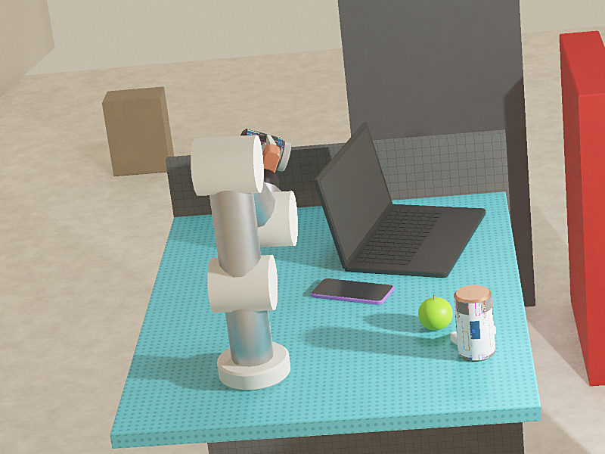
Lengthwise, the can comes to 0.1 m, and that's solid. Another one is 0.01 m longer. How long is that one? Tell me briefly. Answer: That comes to 0.11 m.
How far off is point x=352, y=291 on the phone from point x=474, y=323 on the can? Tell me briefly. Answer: 0.28 m
